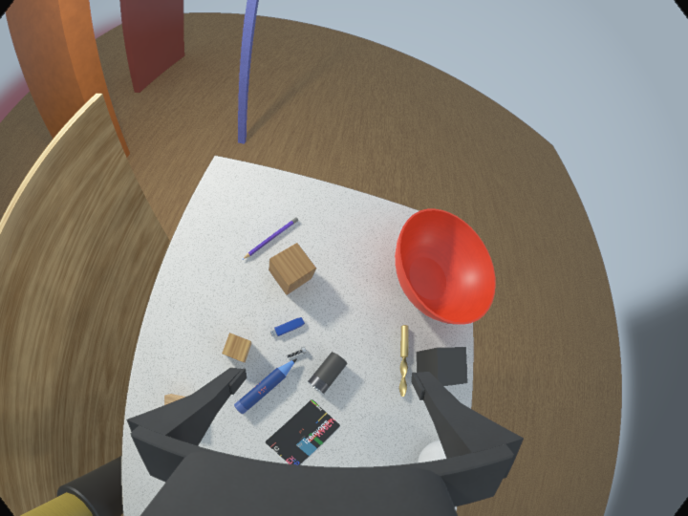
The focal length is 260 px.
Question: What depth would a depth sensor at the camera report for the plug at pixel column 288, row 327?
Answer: 0.32m from the camera.

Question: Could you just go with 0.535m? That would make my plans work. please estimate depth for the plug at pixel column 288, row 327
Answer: Roughly 0.32m.

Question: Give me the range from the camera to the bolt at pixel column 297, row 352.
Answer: Looks like 0.312m.

